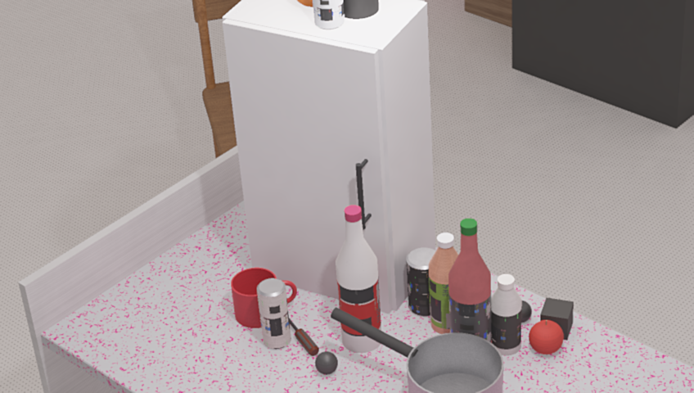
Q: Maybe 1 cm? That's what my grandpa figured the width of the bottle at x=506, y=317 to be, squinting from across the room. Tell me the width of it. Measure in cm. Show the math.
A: Depth ≈ 280.7 cm
Endpoints: (492, 314), (520, 314)
Size in the image = 520 − 492 = 28 px
Focal length ≈ 1550 px
Actual size = depth × size in the image ÷ focal length = 280.7 × 28 ÷ 1550 = 5.1 cm
